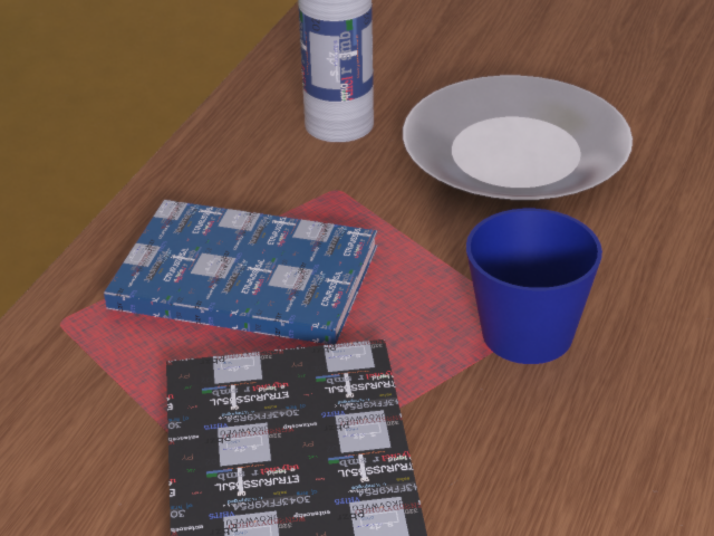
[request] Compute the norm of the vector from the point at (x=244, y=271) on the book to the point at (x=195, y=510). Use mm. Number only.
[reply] 233
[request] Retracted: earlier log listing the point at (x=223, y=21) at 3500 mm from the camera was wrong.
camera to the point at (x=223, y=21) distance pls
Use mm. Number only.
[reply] 3239
